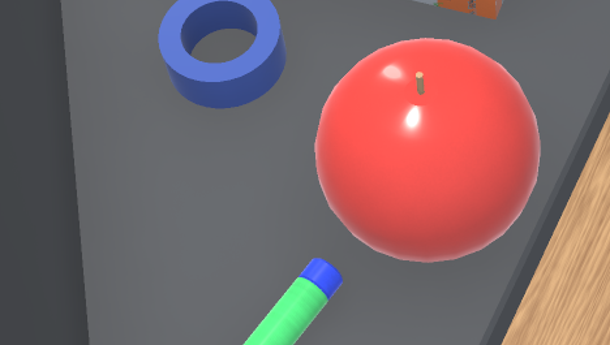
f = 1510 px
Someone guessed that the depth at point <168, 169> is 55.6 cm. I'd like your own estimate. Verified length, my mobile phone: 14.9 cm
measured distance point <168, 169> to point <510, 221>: 14.8 cm
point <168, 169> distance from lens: 61.1 cm
